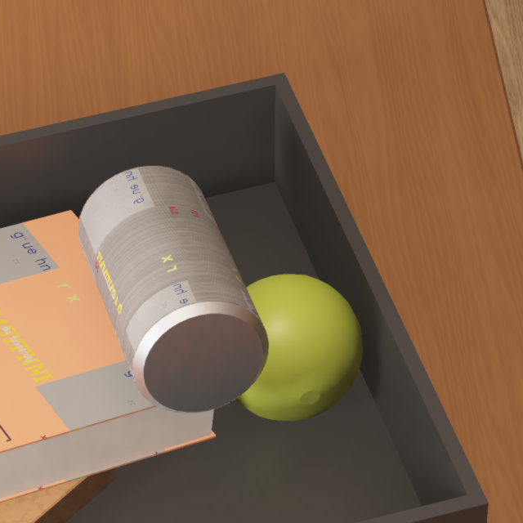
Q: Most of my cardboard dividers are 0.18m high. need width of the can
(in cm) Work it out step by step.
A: Distance from the camera: about 138.6 cm
Edges: (109, 316), (233, 262)
Span in the image = sqrt((233 - 109)^2 + (316 - 262)^2) = 135 px
Focal length: about 2910 px
Physical span = distance from the camera * span in the image / focal length = 138.6 * 135 / 2910 = 6.4 cm
